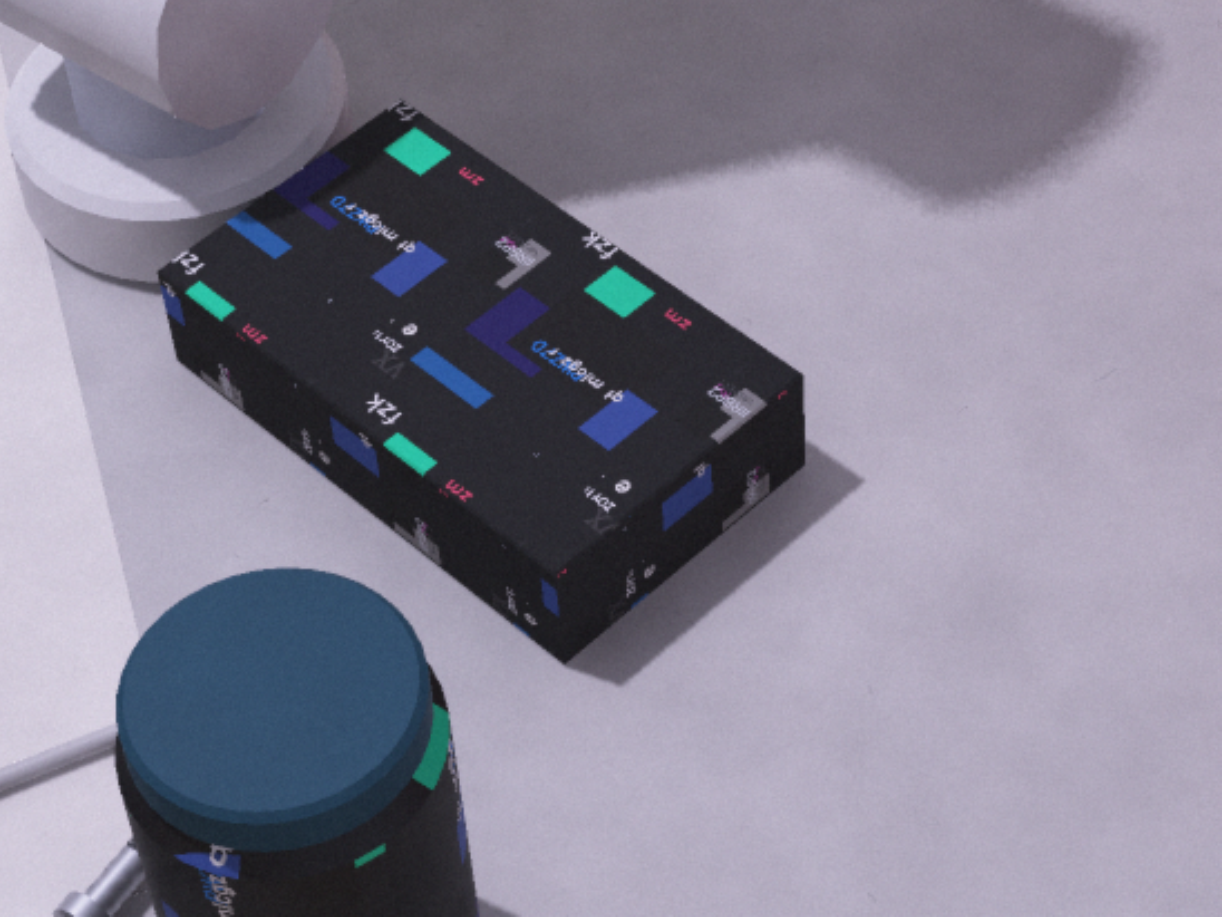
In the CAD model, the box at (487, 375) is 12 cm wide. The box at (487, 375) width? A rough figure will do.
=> 12 cm
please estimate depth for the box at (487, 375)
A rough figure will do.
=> 106 cm
